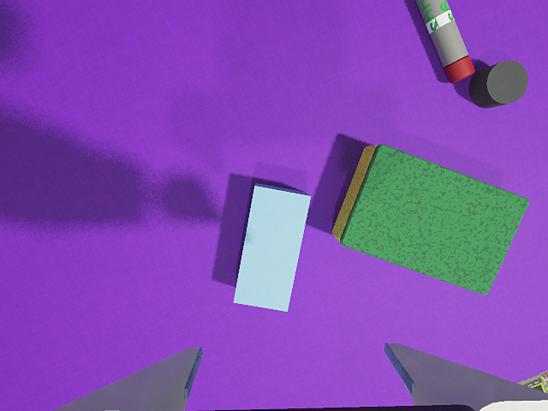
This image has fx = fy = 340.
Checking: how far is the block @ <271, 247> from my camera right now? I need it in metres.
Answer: 0.24 metres
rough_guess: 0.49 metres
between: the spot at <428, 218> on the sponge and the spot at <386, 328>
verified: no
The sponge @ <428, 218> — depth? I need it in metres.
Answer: 0.23 metres
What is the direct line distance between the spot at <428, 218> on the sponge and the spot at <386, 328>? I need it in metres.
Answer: 0.1 metres
